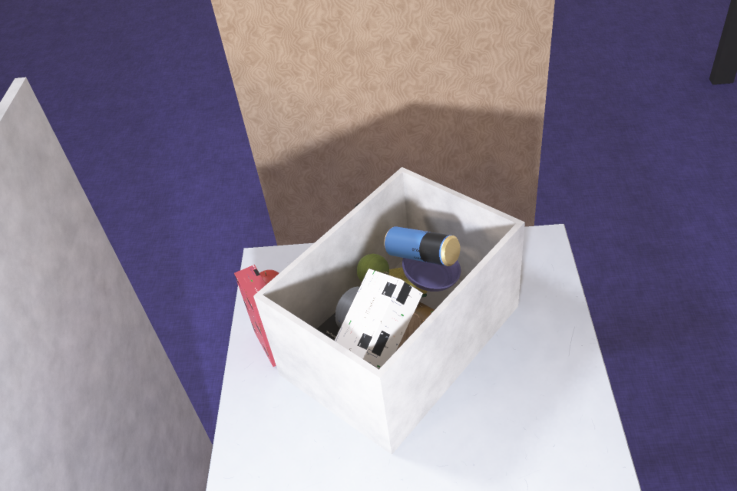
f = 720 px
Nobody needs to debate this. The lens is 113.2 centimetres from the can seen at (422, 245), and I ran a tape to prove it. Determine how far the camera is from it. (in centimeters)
113.2 centimetres from the camera.

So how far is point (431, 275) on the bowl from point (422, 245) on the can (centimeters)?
9.8 centimetres

